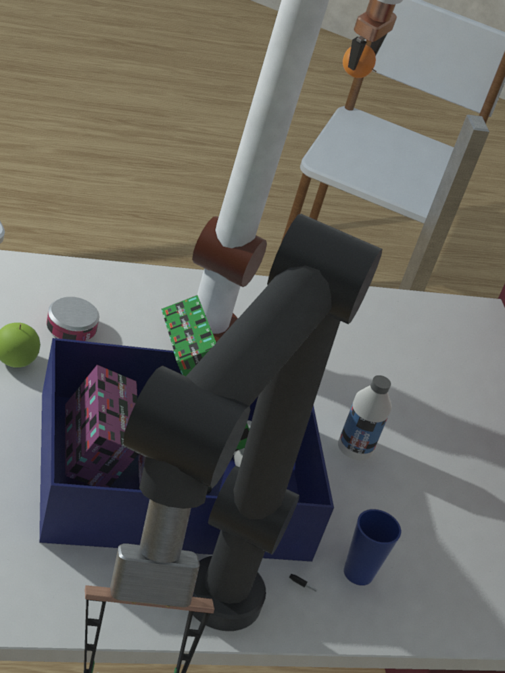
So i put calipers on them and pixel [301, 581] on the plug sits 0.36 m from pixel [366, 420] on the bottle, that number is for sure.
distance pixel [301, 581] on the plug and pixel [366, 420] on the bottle 0.36 m
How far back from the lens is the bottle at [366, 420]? approx. 2.47 m
